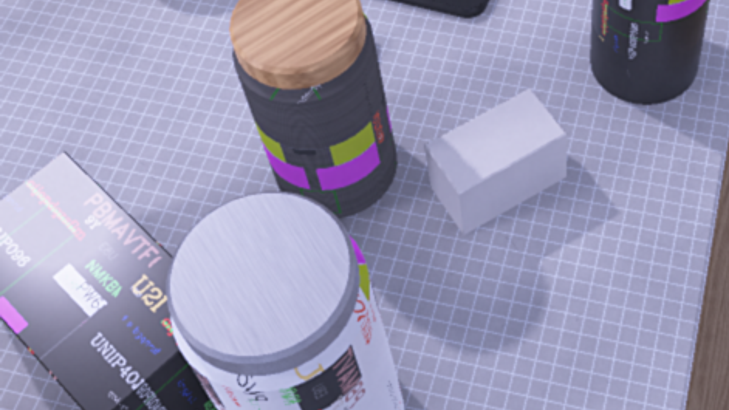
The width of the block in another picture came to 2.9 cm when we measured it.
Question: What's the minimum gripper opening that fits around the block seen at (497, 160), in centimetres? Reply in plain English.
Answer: It measures about 7 cm.

